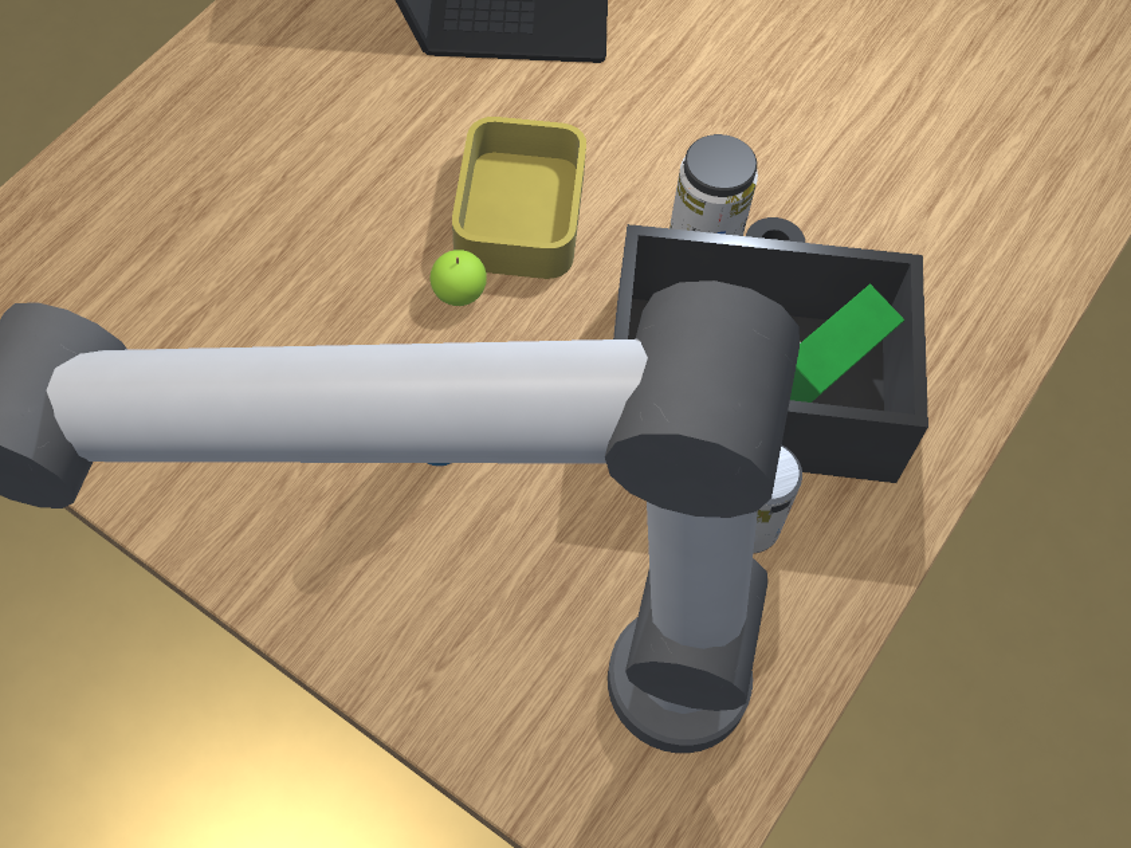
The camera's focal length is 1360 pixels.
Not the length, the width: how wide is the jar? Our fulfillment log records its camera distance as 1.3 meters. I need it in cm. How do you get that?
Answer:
Depth ≈ 130.0 cm (given)
Edges: (679, 178), (753, 191)
Size in the image = √((753 − 679)² + (191 − 178)²) = 75 px
Actual size = depth × size in the image / focal length = 130.0 × 75 / 1360 = 7.2 cm
